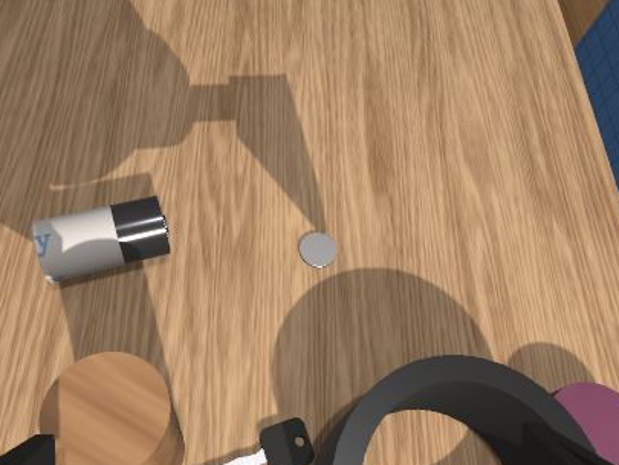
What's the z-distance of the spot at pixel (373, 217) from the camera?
10.9 inches
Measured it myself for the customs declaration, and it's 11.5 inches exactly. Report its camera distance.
11.5 inches
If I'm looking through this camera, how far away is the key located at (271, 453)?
8.8 inches
